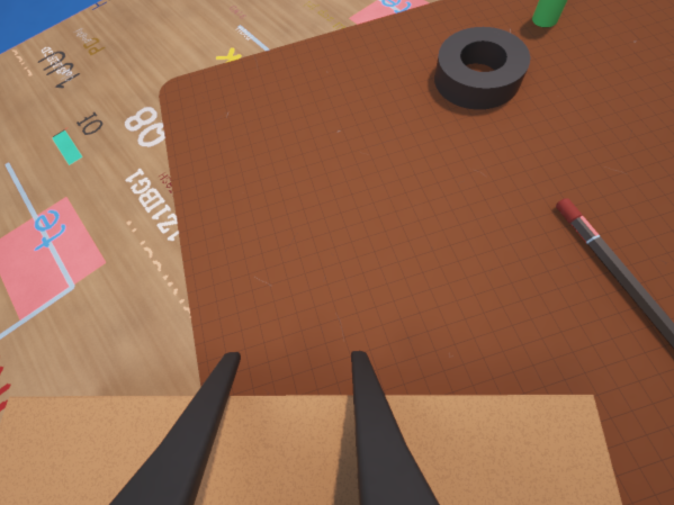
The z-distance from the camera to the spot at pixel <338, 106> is 290mm.
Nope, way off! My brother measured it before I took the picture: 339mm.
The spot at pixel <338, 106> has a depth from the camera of 339mm.
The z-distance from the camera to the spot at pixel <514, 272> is 260mm.
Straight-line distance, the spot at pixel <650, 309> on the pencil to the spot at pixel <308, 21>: 385mm.
